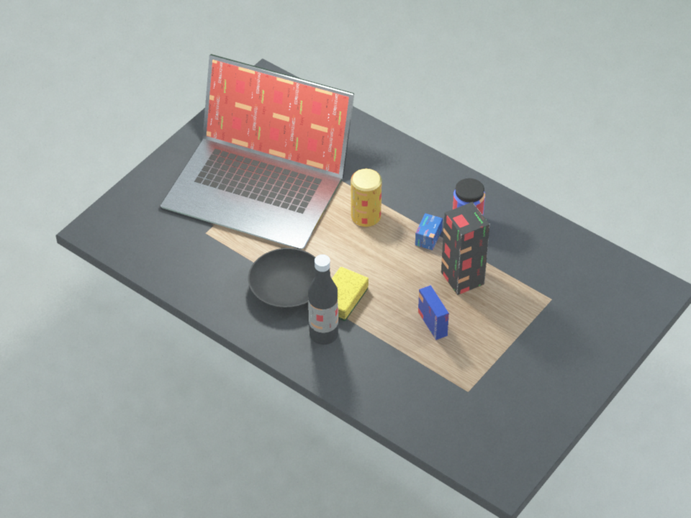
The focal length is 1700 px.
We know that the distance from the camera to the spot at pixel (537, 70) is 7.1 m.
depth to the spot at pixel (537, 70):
7.1 m
